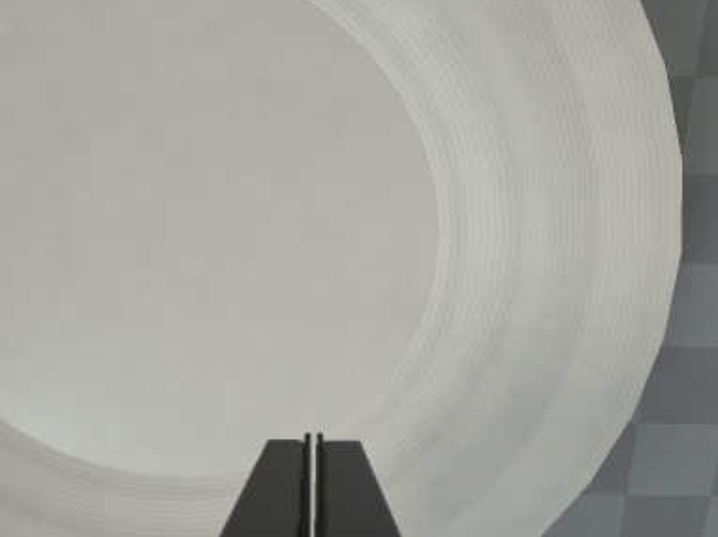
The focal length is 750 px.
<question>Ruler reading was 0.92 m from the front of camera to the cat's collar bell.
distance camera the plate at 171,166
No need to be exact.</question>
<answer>Maybe 0.19 m.</answer>
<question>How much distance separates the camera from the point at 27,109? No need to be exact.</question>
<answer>Around 0.18 m.</answer>
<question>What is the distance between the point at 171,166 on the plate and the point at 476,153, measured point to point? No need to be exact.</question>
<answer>Roughly 0.08 m in a straight line.</answer>
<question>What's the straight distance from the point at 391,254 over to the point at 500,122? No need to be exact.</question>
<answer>Roughly 0.05 m in a straight line.</answer>
